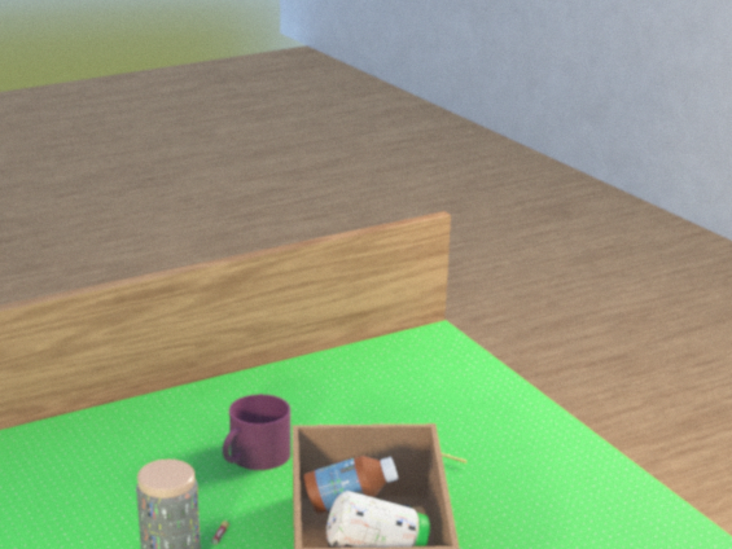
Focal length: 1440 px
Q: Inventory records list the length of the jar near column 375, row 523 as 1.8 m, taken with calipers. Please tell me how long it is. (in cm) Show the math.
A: 1.8 m can't be right, so I'll go by the picture.
Distance from the camera ≈ 182.9 cm
Edge pixels: (329, 519), (428, 519)
Apparent span = 428 - 329 = 99 px
Real span = distance from the camera × apparent span / focal length = 182.9 × 99 / 1440 = 12.6 cm
